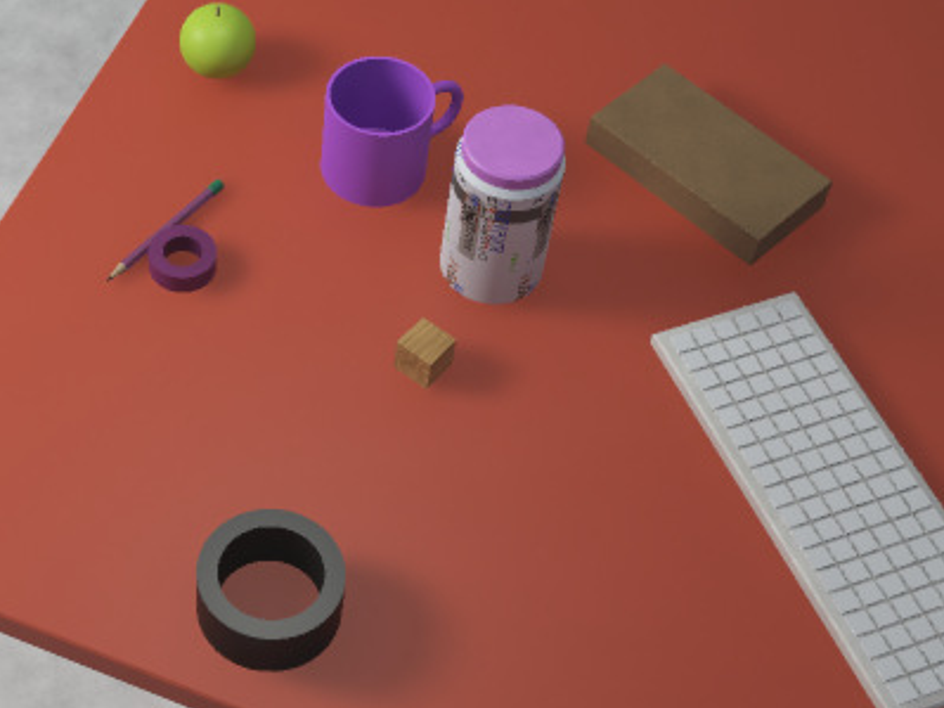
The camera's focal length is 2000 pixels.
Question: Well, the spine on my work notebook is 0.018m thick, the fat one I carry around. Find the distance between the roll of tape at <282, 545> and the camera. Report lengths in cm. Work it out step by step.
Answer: Physical size ≈ 10.3 cm
Opposite edges: (197, 590), (344, 590)
Size in the image = 344 - 197 = 147 px
Distance from the camera = focal length · physical size / size in the image = 2000 · 10.3 / 147 = 140.1 cm
